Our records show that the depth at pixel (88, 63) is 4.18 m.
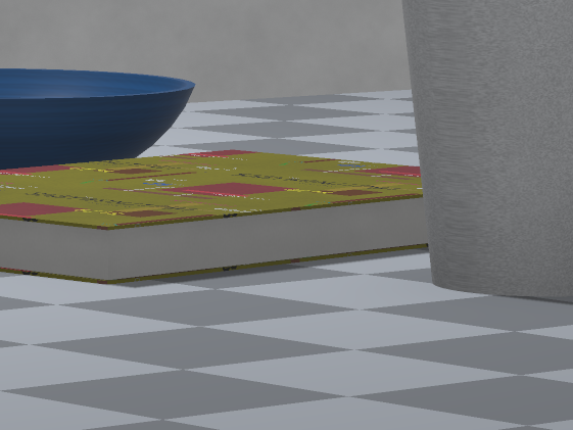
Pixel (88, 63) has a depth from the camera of 4.18 m.
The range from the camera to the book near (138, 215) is 1.27 m.
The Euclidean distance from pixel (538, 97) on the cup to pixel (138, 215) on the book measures 0.13 m.
